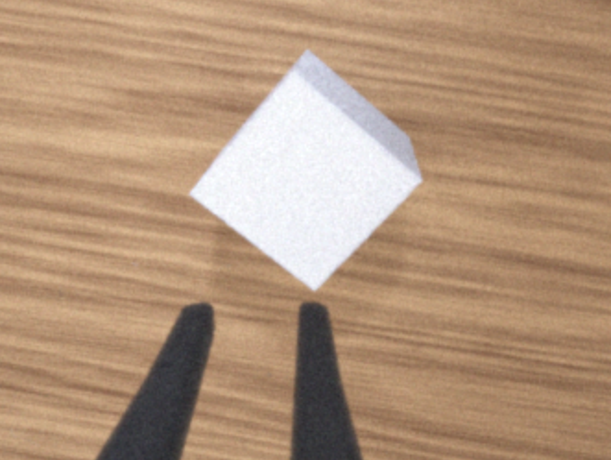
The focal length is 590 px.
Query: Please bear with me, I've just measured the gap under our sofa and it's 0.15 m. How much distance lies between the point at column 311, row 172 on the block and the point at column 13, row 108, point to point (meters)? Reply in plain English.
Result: Straight-line distance, the point at column 311, row 172 on the block to the point at column 13, row 108: 0.11 m.
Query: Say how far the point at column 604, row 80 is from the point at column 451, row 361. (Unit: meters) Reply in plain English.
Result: Measured point to point, the point at column 604, row 80 and the point at column 451, row 361 are 0.11 m apart.
